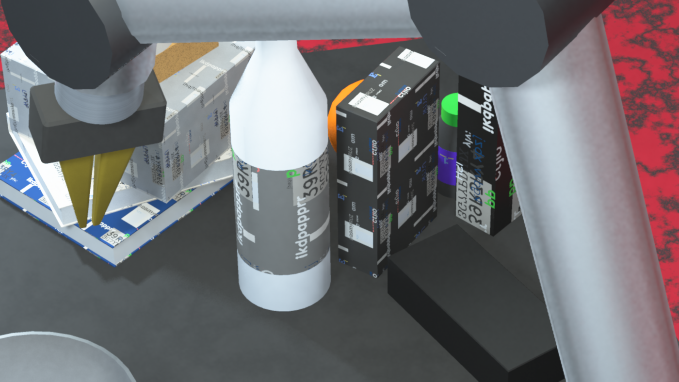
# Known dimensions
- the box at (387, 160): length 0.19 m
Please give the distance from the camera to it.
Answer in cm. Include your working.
True span = 19.0 cm (given)
Edge pixels: (384, 271), (388, 56)
Span in the image = √((388 − 384)² + (271 − 56)²) = 215 px
Focal length ≈ 2350 px
Distance = focal length × true span / span in the image = 2350 × 19.0 / 215 = 207.7 cm
